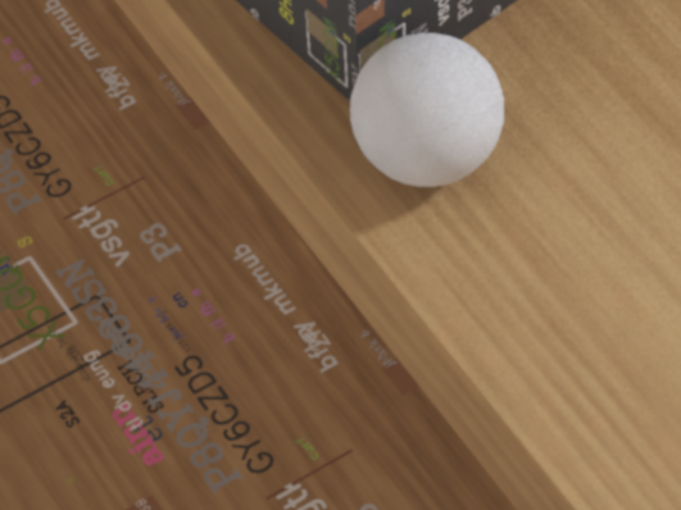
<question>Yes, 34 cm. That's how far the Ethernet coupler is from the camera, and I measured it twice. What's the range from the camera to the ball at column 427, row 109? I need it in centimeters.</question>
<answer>Estimated at 68.2 cm.</answer>
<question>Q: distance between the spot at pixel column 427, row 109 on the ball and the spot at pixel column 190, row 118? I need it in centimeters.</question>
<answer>About 103.4 cm apart.</answer>
